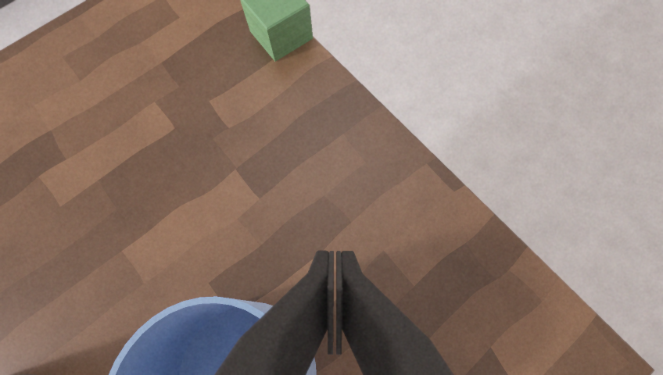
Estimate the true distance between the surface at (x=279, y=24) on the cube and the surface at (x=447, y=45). Approximately 94.6 cm.
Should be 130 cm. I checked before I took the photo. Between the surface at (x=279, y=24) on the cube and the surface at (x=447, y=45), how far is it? I get 130 cm.
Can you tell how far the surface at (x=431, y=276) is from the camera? That's 35.9 cm.
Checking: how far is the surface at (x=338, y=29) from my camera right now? 155.3 cm.
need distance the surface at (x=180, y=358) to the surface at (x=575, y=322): 35.7 cm
